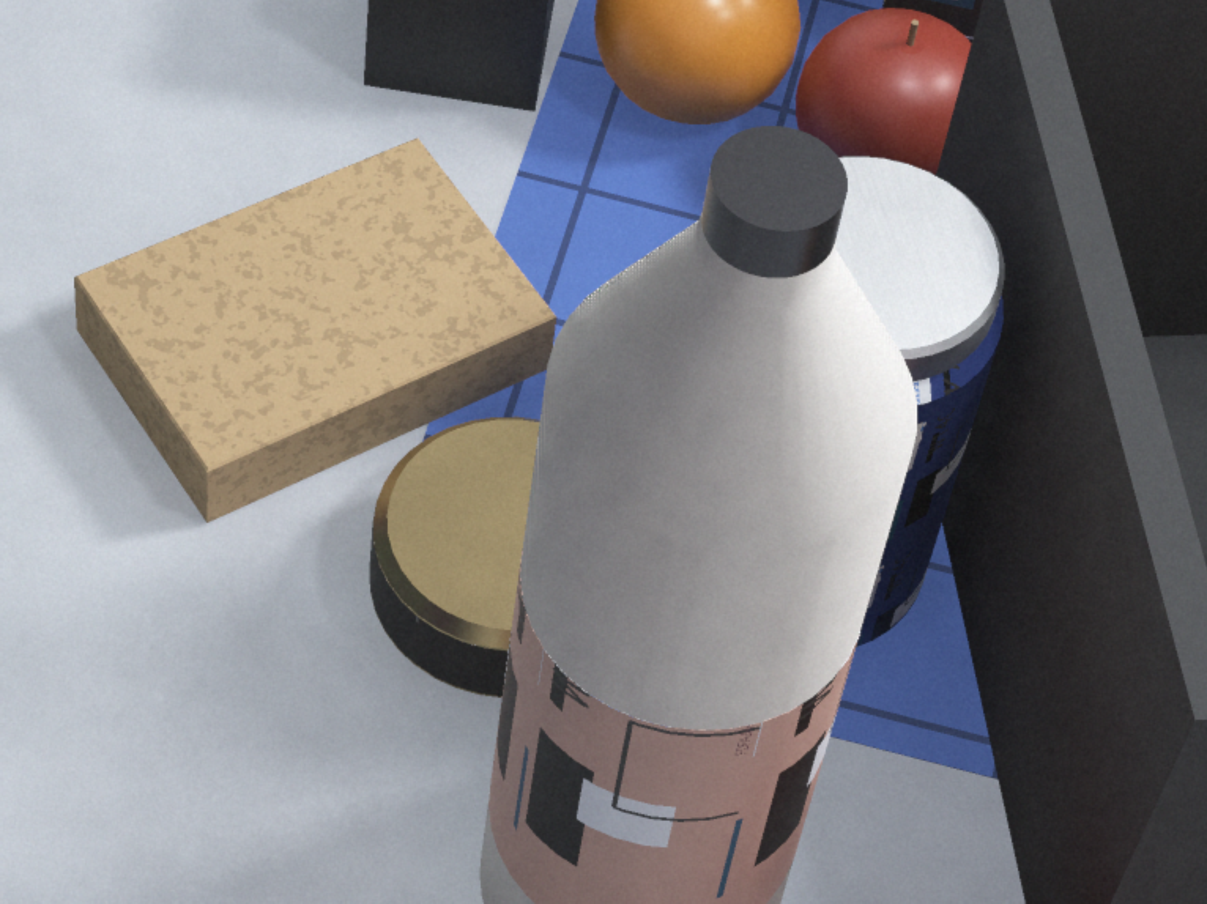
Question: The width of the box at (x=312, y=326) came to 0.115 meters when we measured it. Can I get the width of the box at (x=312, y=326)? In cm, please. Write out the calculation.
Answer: Actual size ≈ 11.5 cm (as stated)
Answer: 11.5 cm
